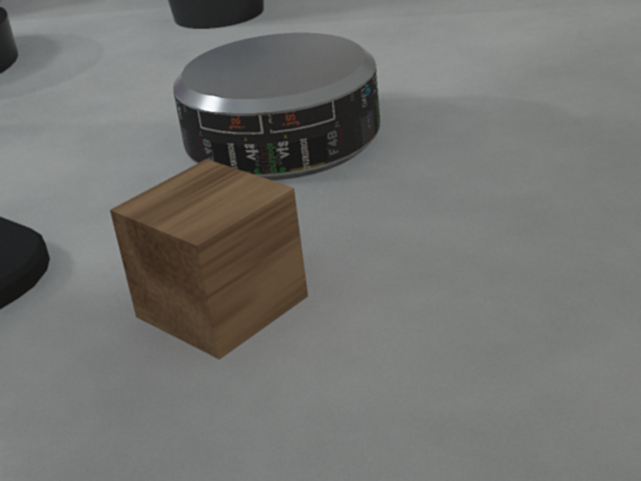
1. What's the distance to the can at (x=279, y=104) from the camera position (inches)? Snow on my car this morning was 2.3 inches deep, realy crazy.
14.1 inches
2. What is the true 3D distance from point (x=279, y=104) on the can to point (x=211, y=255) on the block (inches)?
4.3 inches
